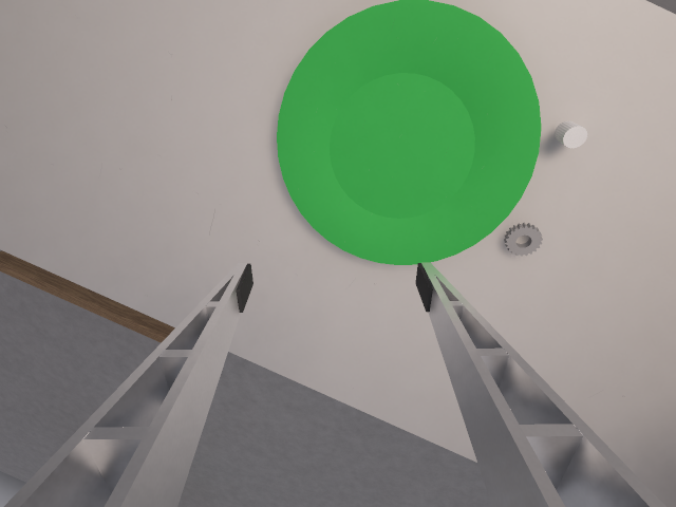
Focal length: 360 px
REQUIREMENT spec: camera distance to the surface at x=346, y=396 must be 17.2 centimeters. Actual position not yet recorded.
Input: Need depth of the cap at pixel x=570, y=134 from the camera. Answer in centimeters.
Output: The distance from the camera to the cap at pixel x=570, y=134 is 27.8 centimeters.
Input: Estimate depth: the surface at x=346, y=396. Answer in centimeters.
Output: The distance from the camera to the surface at x=346, y=396 is 51.9 centimeters.
